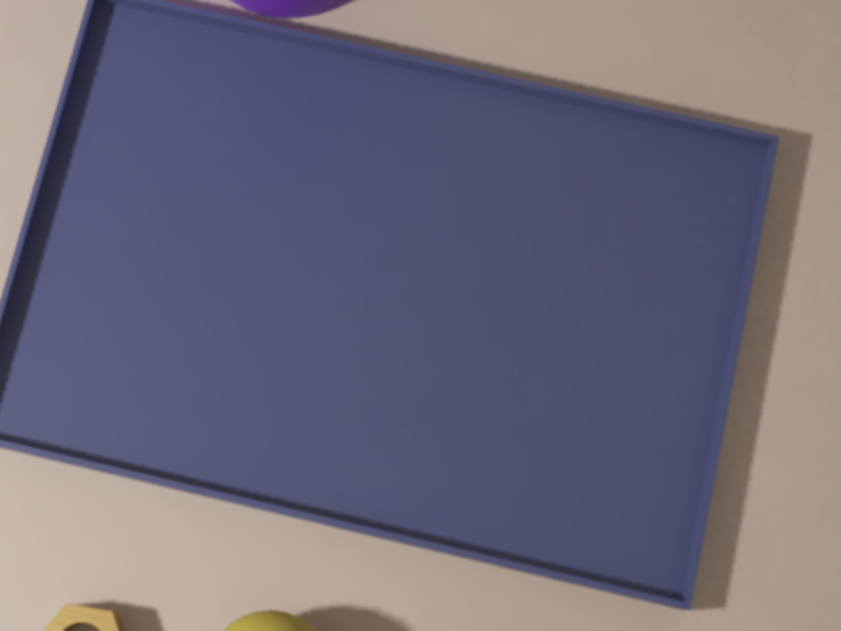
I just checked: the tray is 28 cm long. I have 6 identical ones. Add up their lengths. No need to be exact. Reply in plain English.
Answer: That comes to 168 cm.
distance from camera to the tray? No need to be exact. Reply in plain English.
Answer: The camera is 62 cm from the tray.
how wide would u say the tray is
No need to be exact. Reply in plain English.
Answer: 19 cm
